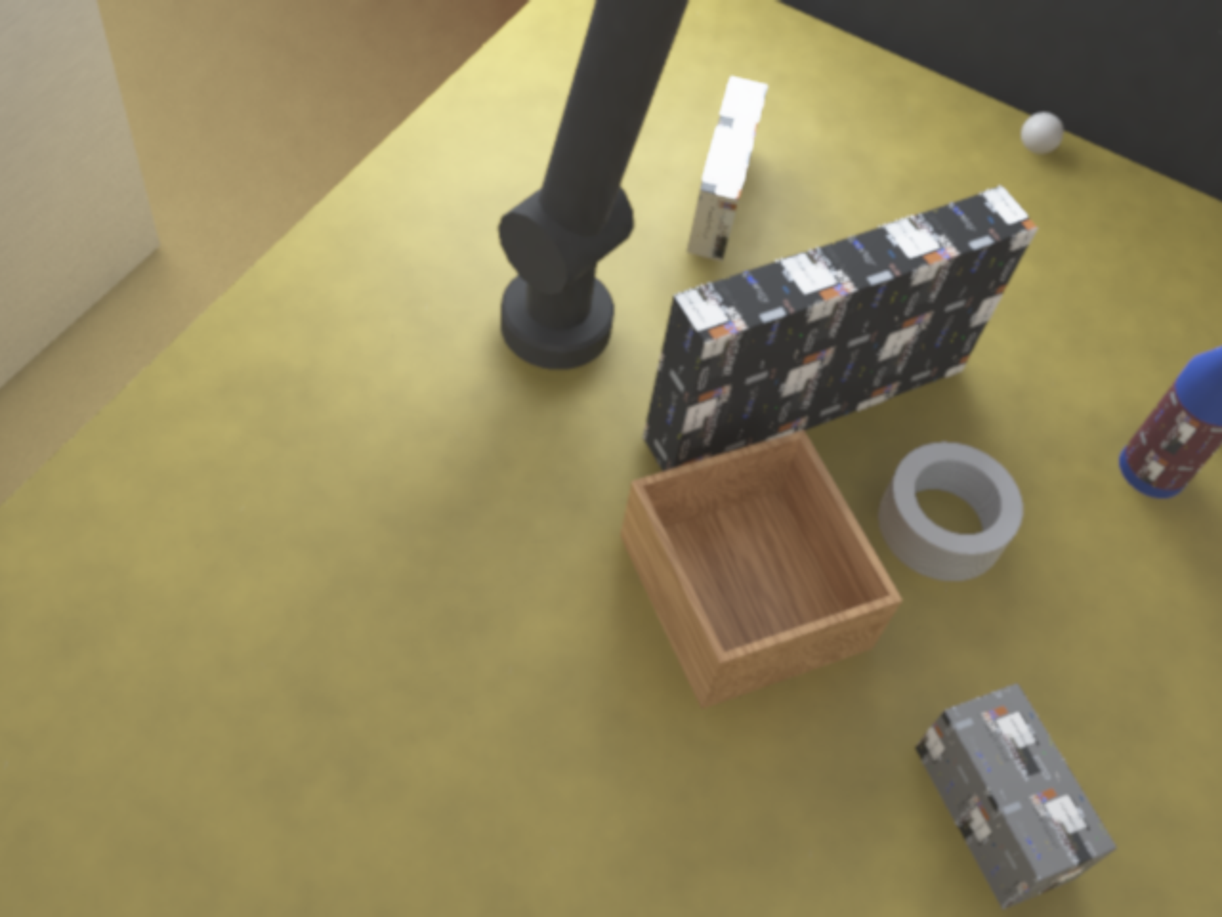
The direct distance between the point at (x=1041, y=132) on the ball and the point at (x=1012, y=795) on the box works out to 0.771 m.
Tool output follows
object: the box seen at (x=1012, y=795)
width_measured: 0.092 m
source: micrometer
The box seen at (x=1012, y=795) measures 0.092 m across.
